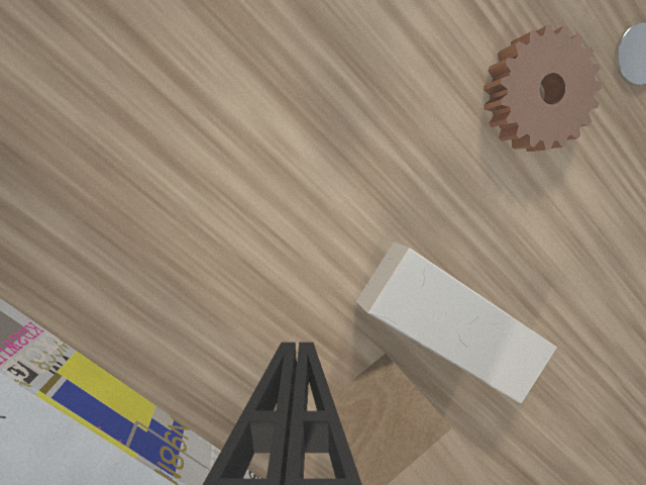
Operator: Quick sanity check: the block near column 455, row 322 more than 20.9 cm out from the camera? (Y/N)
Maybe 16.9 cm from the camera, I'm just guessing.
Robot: N.
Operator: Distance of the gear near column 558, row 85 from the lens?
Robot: The gear near column 558, row 85 sits 15.6 cm from the camera.
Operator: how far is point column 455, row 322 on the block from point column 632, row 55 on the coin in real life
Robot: The straight-line distance between point column 632, row 55 on the coin and point column 455, row 322 on the block is 14 cm.
